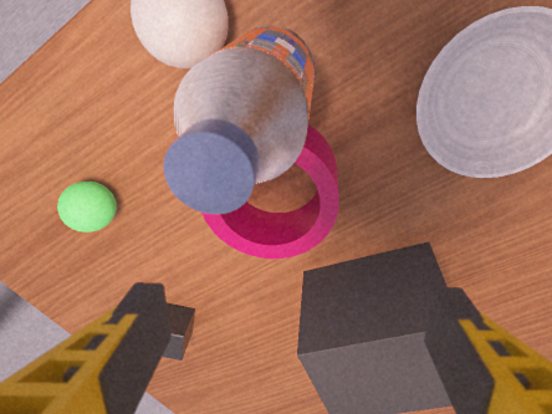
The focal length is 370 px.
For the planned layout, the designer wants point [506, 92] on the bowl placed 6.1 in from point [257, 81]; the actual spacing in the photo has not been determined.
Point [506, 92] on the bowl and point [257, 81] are 8 in apart.
